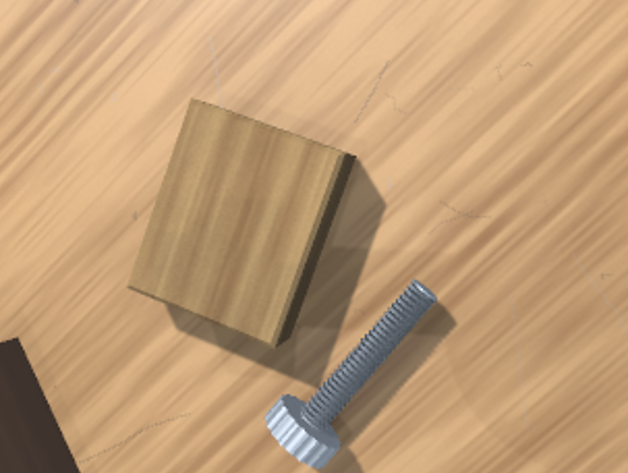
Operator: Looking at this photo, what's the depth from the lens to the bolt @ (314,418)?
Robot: 232 millimetres
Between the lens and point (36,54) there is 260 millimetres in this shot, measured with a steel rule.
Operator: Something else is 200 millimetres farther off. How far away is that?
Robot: 460 millimetres
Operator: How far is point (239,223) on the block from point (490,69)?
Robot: 74 millimetres
